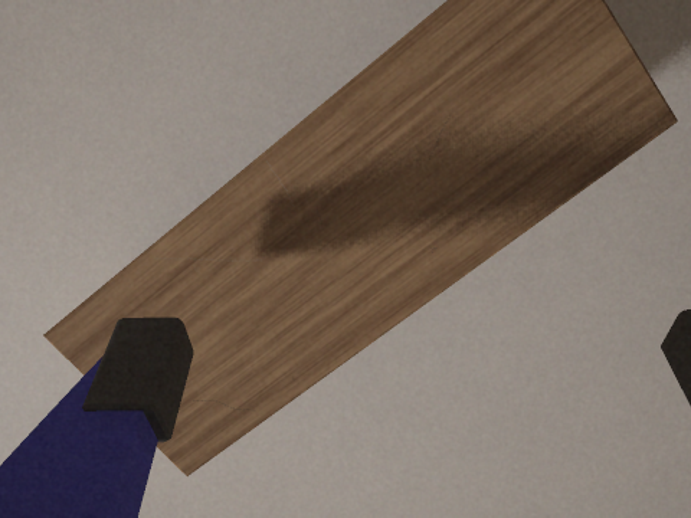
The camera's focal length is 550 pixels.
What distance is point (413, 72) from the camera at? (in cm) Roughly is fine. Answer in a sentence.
The distance between the lens and point (413, 72) is 10 centimetres.
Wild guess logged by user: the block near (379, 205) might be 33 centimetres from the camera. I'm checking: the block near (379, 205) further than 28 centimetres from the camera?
No
